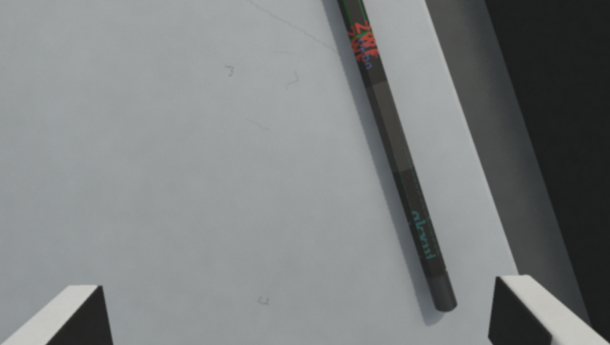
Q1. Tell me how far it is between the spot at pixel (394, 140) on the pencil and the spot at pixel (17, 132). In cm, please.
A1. 13.6

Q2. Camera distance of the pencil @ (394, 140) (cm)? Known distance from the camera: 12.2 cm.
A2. 12.2

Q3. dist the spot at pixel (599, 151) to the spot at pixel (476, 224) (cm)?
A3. 52.3

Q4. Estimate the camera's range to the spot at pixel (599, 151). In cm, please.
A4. 52.1

